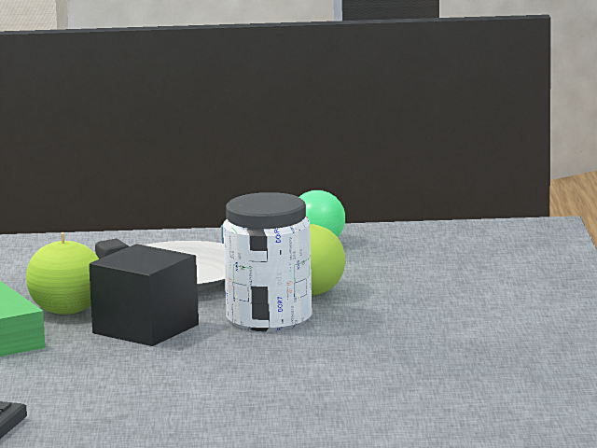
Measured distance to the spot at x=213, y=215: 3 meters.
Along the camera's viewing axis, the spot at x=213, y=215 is 3 meters out.
